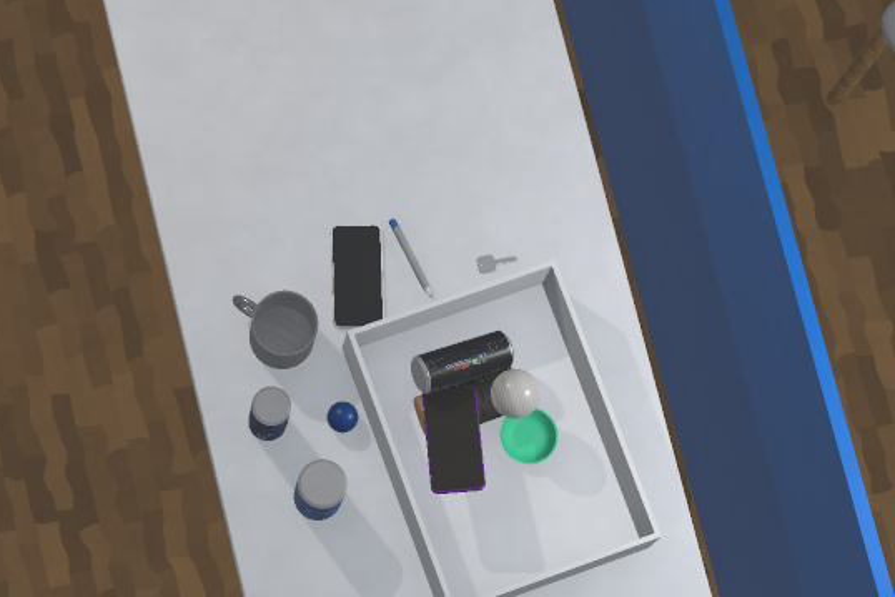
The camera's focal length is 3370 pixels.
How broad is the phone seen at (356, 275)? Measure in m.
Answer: 0.07 metres
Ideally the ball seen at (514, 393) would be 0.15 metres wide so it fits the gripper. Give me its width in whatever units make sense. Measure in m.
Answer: 0.06 metres
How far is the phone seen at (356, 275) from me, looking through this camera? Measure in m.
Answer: 4.65 metres
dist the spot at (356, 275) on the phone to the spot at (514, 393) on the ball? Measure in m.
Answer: 0.3 metres
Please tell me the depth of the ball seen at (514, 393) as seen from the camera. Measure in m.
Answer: 4.49 metres
